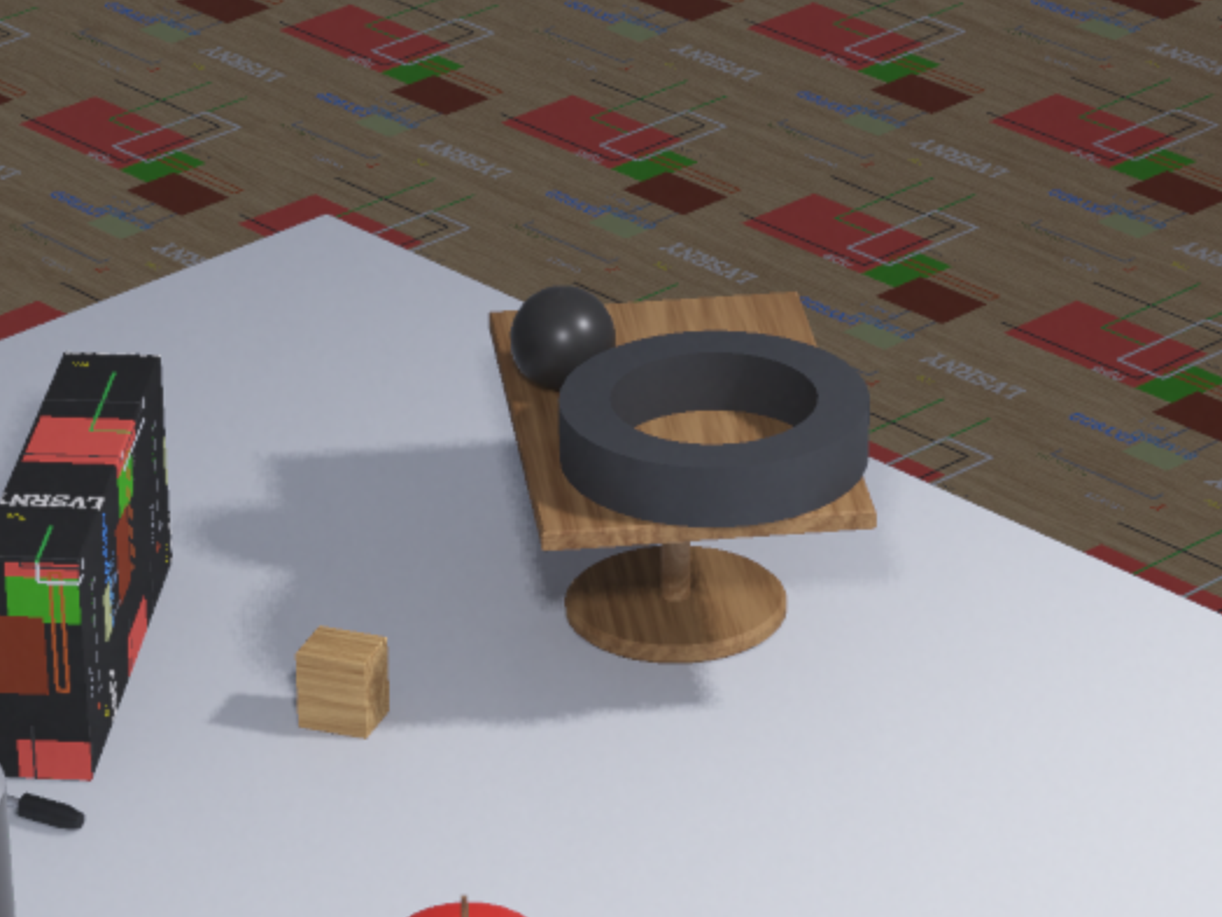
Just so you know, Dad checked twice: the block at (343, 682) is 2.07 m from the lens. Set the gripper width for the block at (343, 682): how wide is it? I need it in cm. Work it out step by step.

Depth = 207.0 cm, as given
Edge pixels: (297, 682), (388, 682)
Apparent size = 388 − 297 = 91 px
Focal length ≈ 5510 px
Actual size = depth × apparent size ÷ focal length = 207.0 × 91 ÷ 5510 = 3.4 cm
